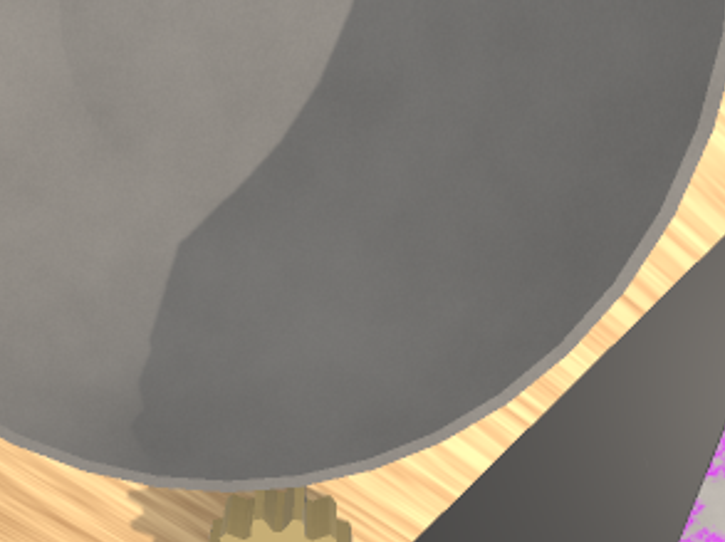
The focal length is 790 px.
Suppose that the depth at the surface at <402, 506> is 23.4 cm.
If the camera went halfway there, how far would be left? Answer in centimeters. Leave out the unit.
11.7

